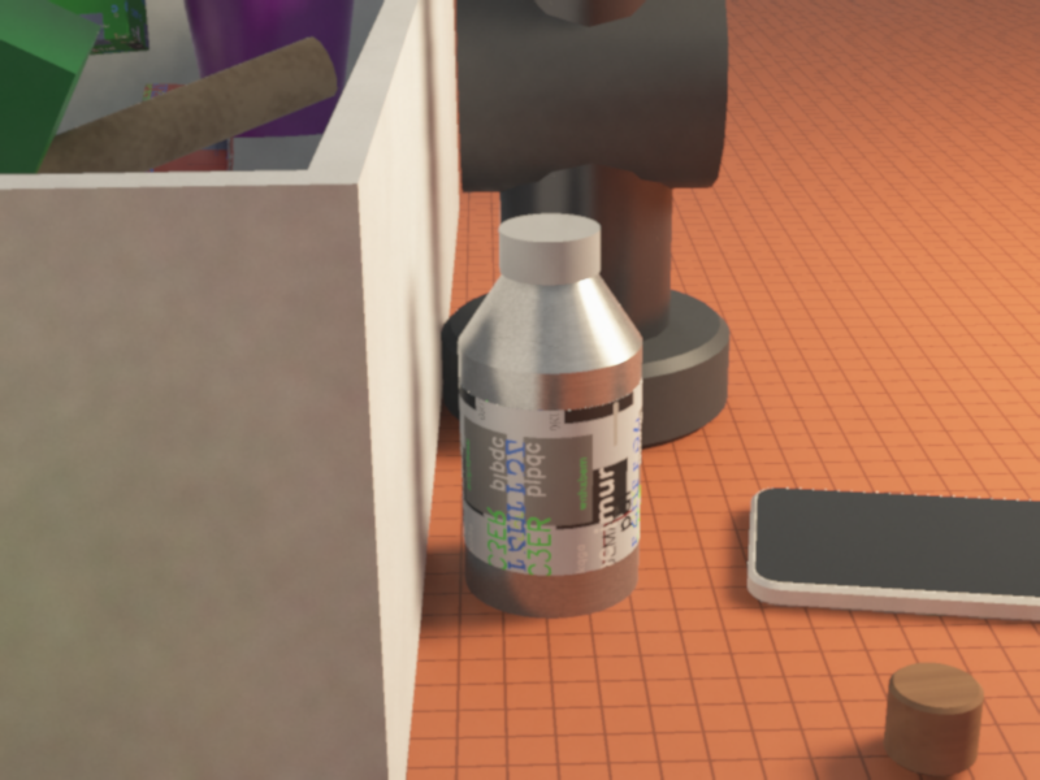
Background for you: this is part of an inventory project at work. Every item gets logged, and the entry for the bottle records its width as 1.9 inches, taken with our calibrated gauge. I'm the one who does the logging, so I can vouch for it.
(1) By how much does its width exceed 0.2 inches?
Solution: It works out to 1.7 inches.
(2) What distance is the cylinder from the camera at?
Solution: The depth is 14.4 inches.
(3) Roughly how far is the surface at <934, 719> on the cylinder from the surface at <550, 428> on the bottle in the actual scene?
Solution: It comes to 4.7 inches.
